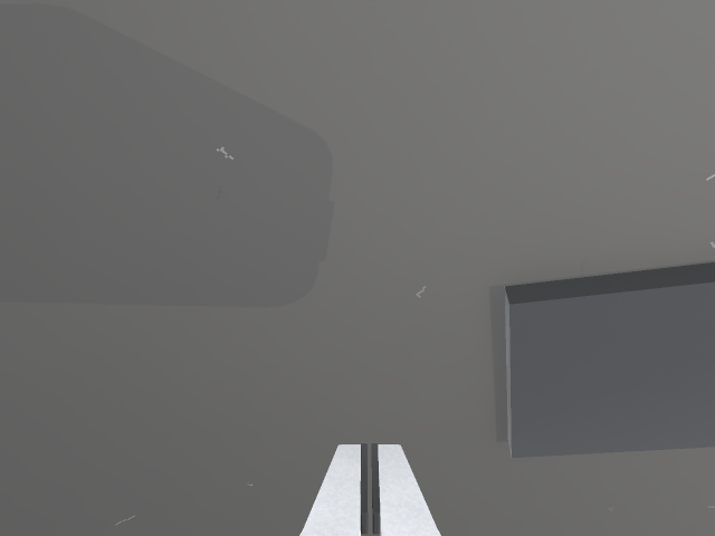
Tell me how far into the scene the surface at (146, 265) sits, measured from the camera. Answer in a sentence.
I'd estimate 16.6 centimetres.

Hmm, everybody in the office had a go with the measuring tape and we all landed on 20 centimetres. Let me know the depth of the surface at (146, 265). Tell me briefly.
20 centimetres.

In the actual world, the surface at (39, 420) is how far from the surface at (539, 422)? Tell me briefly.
28.5 centimetres

